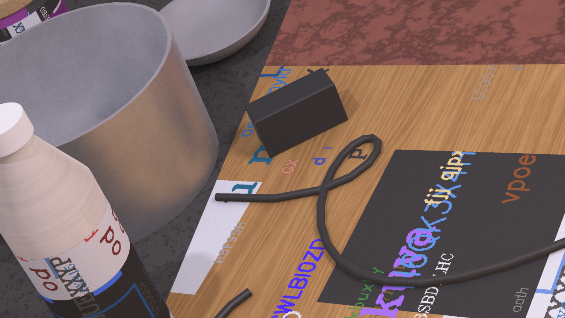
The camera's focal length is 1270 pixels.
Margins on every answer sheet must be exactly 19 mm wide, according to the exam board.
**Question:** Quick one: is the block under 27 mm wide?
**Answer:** no

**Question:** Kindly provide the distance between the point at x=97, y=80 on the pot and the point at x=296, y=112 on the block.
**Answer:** Somewhere around 184 mm.

